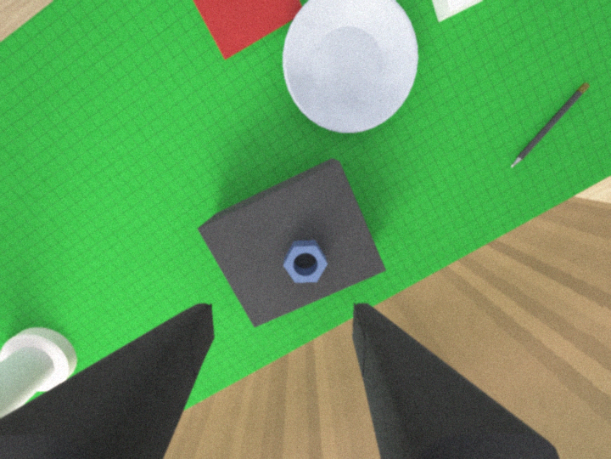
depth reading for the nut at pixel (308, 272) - 13 inches
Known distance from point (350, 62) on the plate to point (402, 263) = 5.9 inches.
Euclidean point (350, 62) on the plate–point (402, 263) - 5.9 inches
